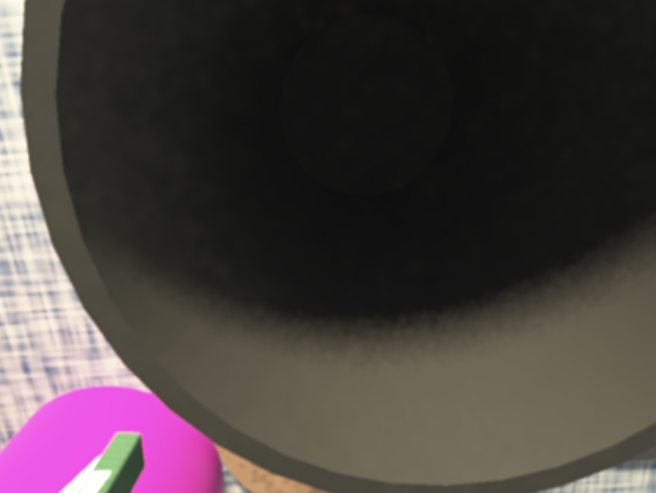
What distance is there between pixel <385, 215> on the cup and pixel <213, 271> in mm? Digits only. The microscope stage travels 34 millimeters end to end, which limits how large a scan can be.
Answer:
73
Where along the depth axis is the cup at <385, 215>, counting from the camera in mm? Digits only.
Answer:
137
